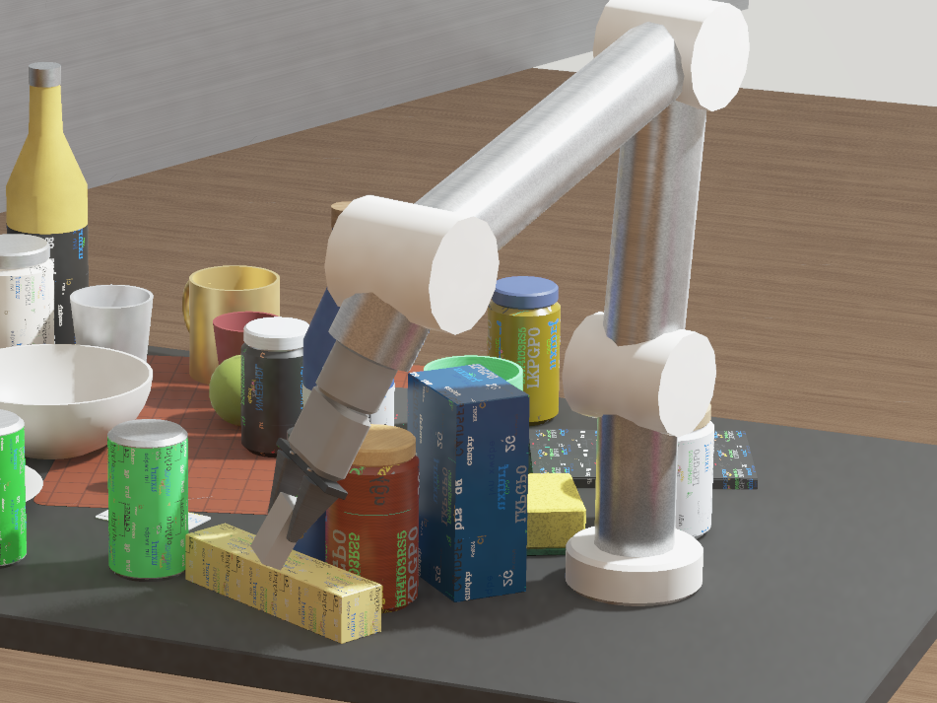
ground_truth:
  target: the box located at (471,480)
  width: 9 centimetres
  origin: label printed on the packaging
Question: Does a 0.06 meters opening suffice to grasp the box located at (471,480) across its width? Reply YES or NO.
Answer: NO

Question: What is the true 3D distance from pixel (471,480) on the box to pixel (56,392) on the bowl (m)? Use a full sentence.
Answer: As the crow flies, pixel (471,480) on the box to pixel (56,392) on the bowl is 0.59 meters.

